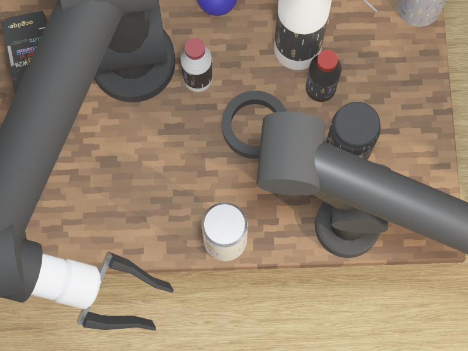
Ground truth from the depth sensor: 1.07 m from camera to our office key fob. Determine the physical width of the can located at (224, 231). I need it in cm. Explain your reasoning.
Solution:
Distance from the camera: about 147.1 cm
Opposite edges: (202, 231), (247, 231)
Apparent size = 247 - 202 = 45 px
Focal length: about 1030 px
True size = distance from the camera * apparent size / focal length = 147.1 * 45 / 1030 = 6.4 cm
